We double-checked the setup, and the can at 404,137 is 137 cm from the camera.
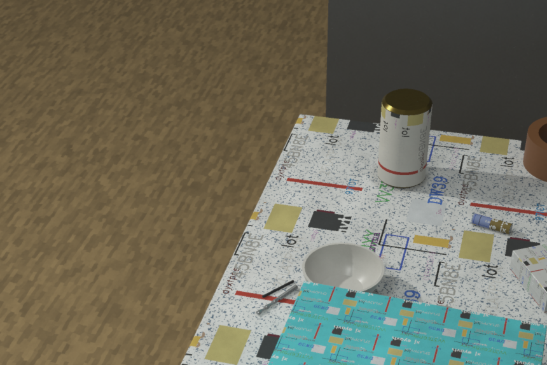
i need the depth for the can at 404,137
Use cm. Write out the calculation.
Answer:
Depth ≈ 137.0 cm, as given
There's nothing to calculate: the depth is 137.0 cm.
